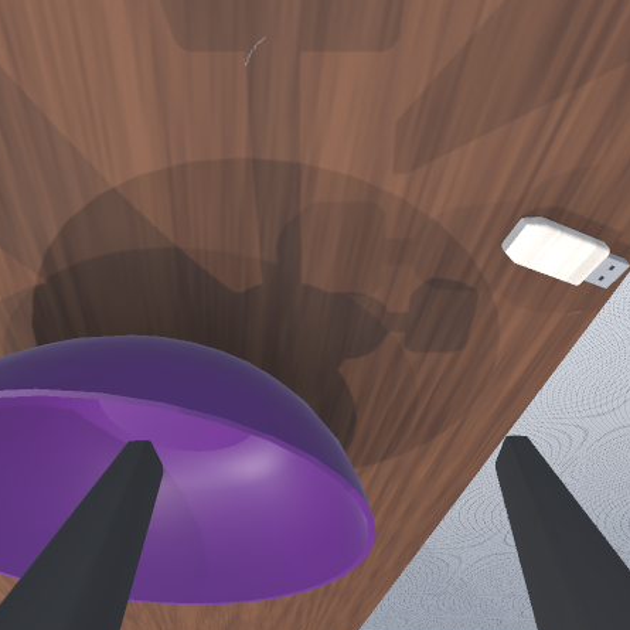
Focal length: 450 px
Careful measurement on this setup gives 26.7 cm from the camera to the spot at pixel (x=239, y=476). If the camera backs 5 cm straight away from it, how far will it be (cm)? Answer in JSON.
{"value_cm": 31.7}
